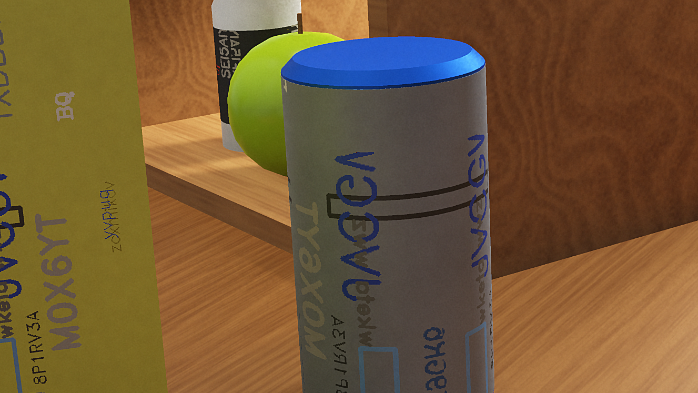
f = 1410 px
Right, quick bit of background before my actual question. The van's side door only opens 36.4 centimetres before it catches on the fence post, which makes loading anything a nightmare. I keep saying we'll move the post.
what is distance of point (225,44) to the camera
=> It's 76.9 centimetres away.
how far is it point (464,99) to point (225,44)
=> My estimate is 35.4 centimetres.
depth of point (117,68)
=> Its depth is about 37.5 centimetres.
